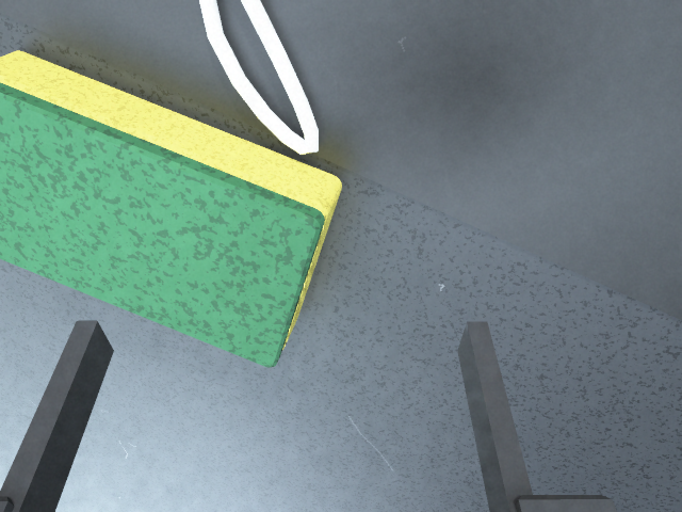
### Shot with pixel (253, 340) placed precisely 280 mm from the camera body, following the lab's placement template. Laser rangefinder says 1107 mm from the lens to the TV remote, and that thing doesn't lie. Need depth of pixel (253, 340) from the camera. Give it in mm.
You said it's 280 mm.

